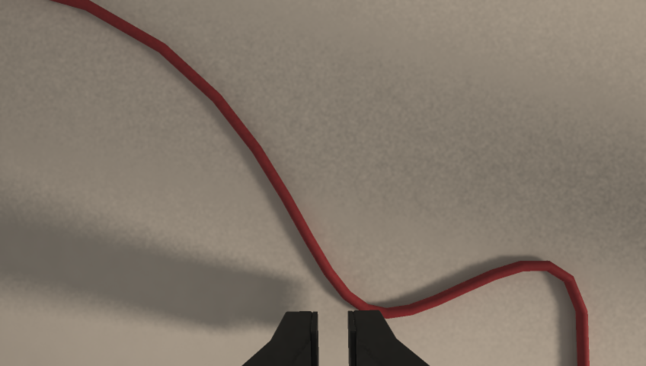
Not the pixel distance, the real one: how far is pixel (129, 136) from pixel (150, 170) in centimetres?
About 1.4cm apart.
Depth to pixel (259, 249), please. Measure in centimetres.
Somewhere near 14.8cm.
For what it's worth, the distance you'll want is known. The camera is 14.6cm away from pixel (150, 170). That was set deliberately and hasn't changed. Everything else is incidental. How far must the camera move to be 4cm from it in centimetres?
Going by the figure you gave, it's 10.6cm.
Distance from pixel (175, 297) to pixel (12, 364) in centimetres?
I get 6.7cm.
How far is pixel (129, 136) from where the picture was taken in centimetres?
That's 14.5cm.
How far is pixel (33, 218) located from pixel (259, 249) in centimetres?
Straight line: 8.3cm.
